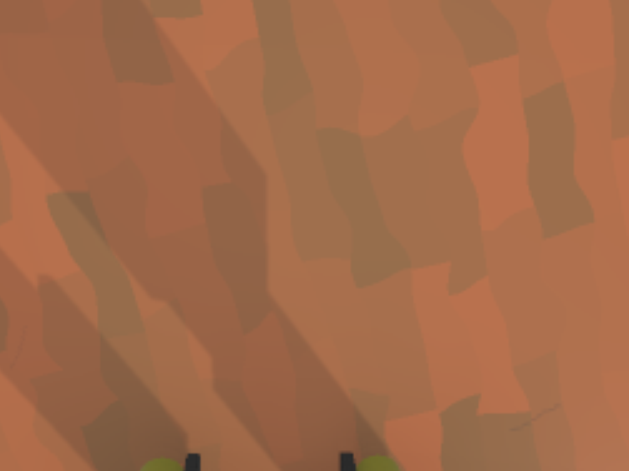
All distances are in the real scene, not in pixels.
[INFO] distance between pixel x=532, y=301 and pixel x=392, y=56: 5 centimetres
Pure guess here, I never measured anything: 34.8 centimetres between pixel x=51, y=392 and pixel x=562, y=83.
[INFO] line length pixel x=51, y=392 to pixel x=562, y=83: 10.5 centimetres
